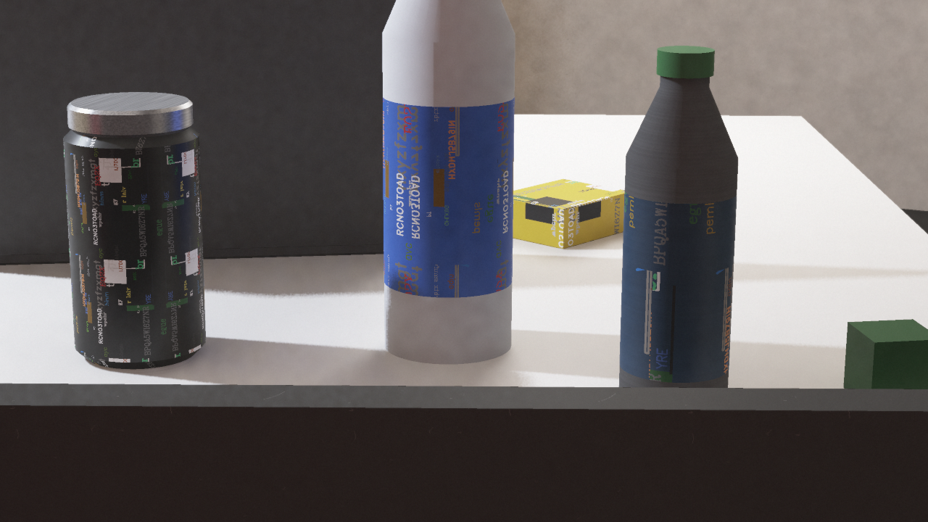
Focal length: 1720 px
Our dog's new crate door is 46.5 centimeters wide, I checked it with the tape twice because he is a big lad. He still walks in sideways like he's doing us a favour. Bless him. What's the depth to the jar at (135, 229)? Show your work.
True size ≈ 7.4 cm
Edge pixels: (68, 232), (202, 228)
Size in pixels = sqrt((202 - 68)^2 + (232 - 228)^2) = 134 px
Distance = focal length * true size / size in pixels = 1720 * 7.4 / 134 = 95.0 cm
